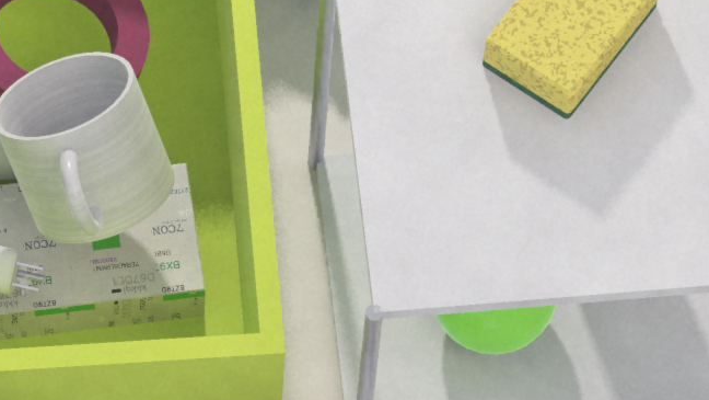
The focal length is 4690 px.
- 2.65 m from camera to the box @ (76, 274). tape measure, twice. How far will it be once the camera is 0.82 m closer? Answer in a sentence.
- That would be 1.83 m.
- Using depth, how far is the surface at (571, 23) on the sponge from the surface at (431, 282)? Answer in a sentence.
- Measured point to point, the surface at (571, 23) on the sponge and the surface at (431, 282) are 0.16 m apart.
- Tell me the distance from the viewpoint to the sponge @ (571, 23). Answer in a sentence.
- The z-distance from the camera to the sponge @ (571, 23) is 2.46 m.
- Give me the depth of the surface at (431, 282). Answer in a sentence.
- The surface at (431, 282) has a depth from the camera of 2.42 m.
